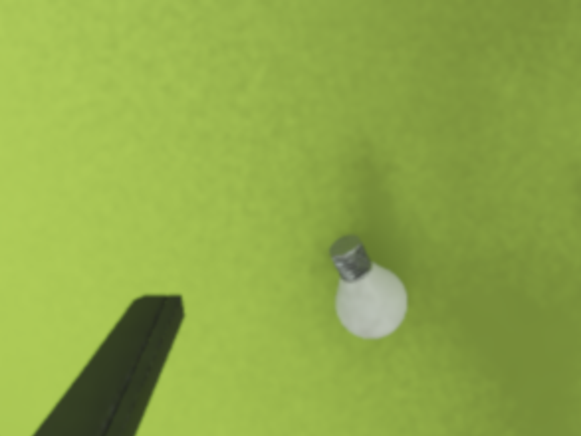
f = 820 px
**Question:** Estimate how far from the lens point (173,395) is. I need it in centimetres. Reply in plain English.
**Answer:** Somewhere near 36.1 cm.

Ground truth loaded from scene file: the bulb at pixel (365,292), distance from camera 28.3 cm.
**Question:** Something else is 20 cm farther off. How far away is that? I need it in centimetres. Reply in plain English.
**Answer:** Going by the figure you gave, it's 48.3 cm.

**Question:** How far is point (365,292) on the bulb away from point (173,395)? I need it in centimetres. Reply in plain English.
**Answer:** It comes to 11.8 cm.

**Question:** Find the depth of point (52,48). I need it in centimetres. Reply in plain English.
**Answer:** Depth: 27 cm.

